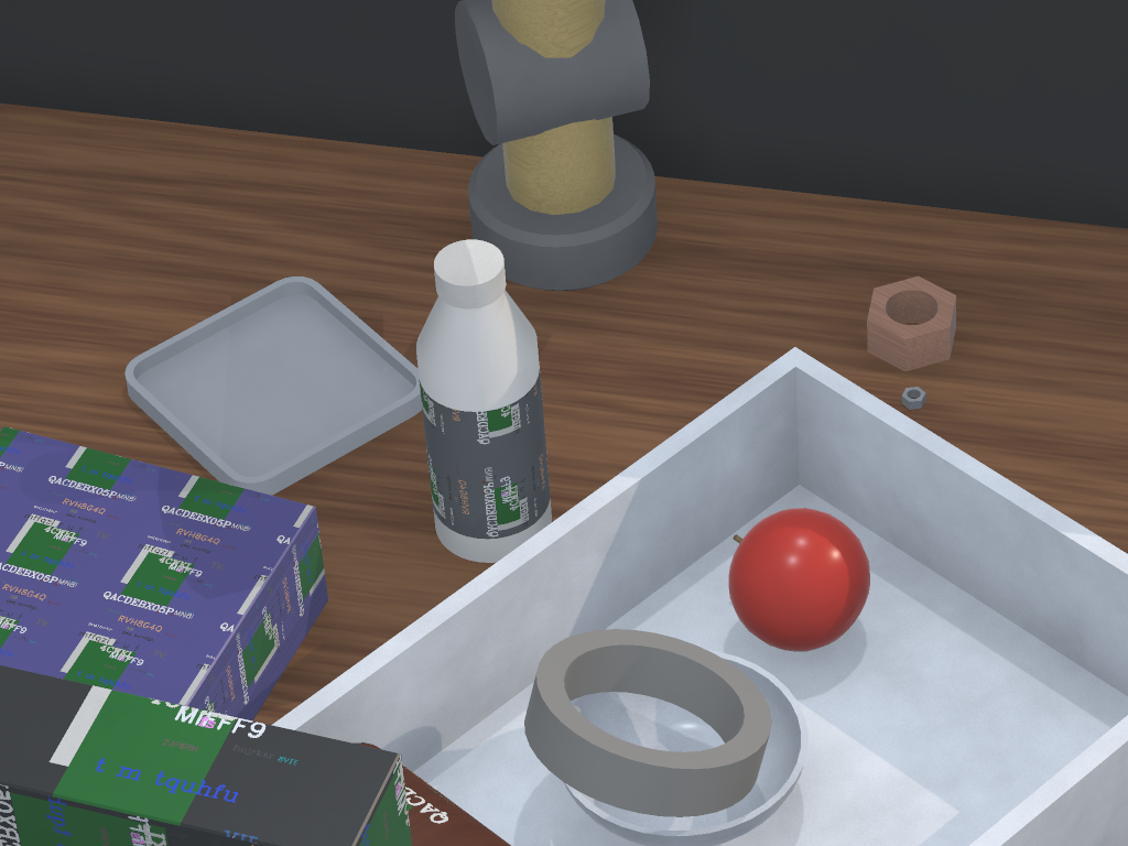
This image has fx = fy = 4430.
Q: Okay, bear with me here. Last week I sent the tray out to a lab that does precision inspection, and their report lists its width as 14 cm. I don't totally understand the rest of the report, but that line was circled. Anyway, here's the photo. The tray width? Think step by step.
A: Actual size ~ 14.0 cm (as stated)
There's nothing to calculate: the width is 14.0 cm.
